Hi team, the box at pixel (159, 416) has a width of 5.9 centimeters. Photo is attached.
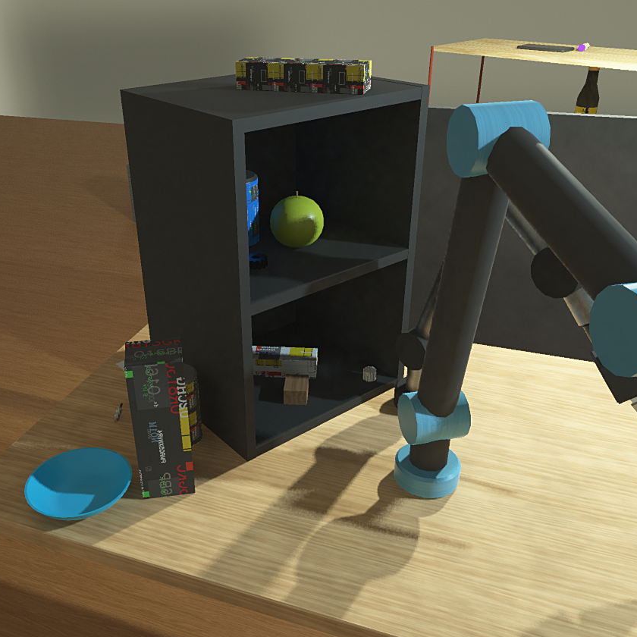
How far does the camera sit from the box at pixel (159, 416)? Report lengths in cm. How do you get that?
Physical size = 5.9 cm, as given
Endpoints: (132, 420), (187, 415)
Size in the image = √((187 − 132)² + (420 − 415)²) = 55 px
Focal length ≈ 690 px
Depth = focal length × physical size / size in the image = 690 × 5.9 / 55 = 74.0 cm
